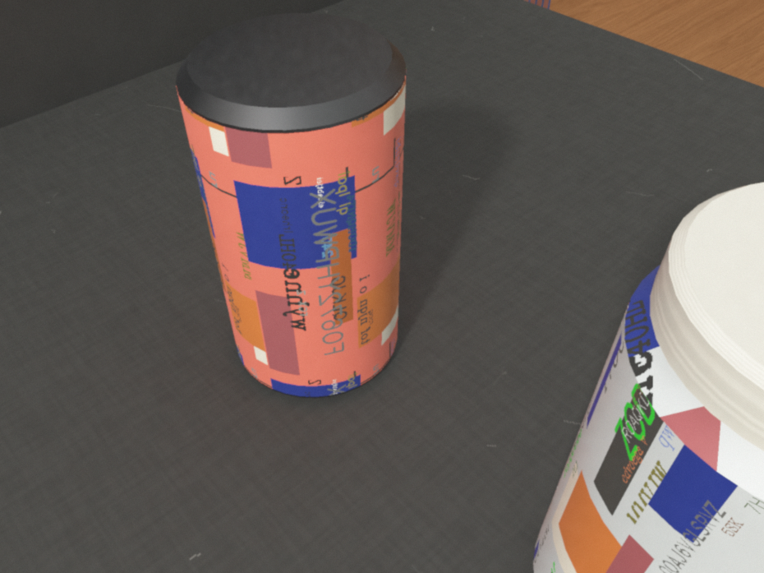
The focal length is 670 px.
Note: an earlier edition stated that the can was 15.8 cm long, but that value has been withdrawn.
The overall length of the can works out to 13.1 cm.
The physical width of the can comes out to 6.1 cm.
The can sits 18.4 cm from the camera.
